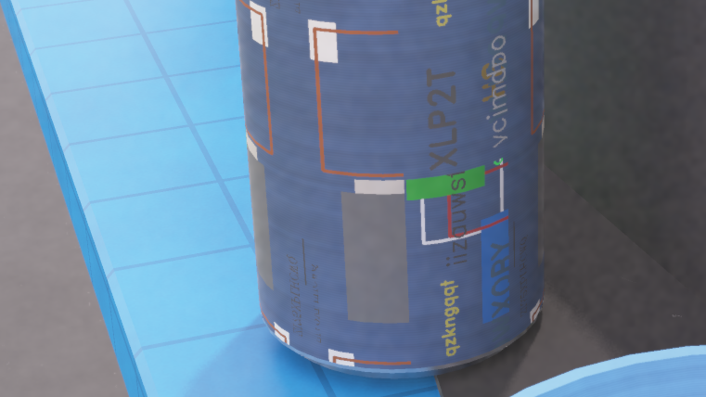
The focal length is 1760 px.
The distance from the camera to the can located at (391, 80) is 351 mm.
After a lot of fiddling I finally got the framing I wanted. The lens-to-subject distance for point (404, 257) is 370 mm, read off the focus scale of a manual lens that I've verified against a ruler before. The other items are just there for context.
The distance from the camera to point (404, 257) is 370 mm.
